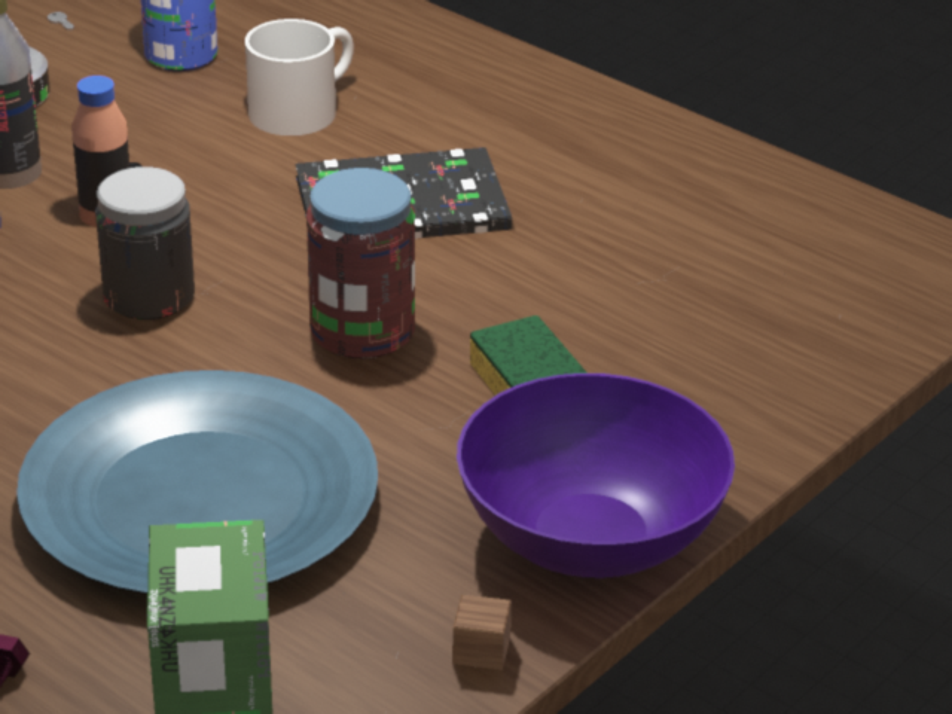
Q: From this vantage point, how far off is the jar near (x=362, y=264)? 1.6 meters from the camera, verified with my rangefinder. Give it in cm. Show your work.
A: Distance from the camera = 160.0 cm, as given
So the depth is 160.0 cm.
